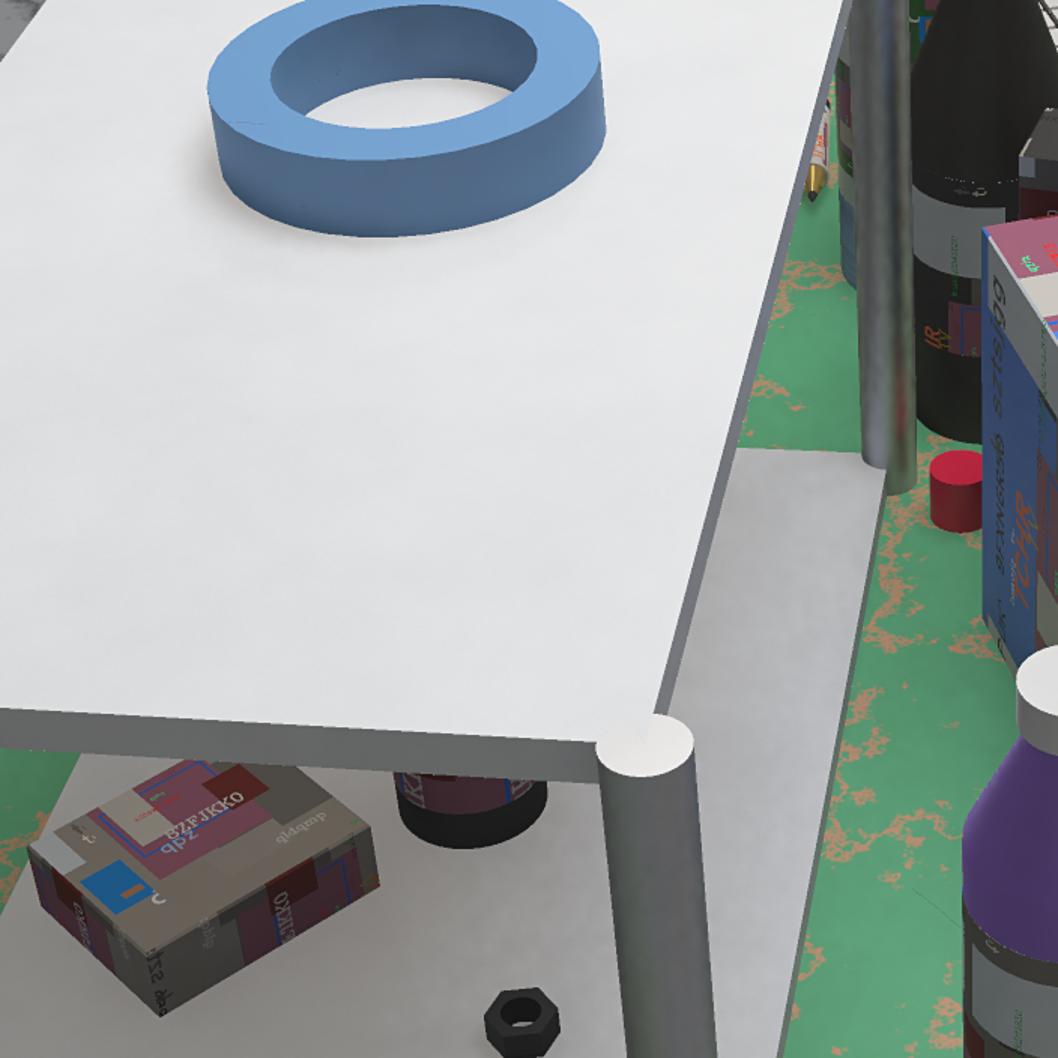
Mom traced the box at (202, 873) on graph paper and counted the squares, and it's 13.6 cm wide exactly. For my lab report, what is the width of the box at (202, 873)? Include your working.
Physical span: about 13.6 cm (given)
There's nothing to calculate: the width is 13.6 cm.
